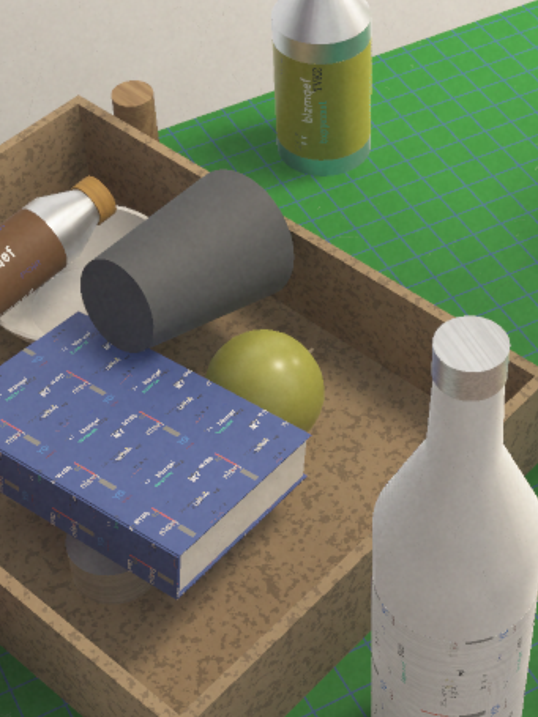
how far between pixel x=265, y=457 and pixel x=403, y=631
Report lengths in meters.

0.192 meters

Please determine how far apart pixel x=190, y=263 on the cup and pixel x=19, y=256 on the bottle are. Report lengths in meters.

0.122 meters

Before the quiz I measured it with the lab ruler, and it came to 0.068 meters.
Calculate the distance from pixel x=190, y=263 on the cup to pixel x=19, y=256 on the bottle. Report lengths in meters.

0.068 meters

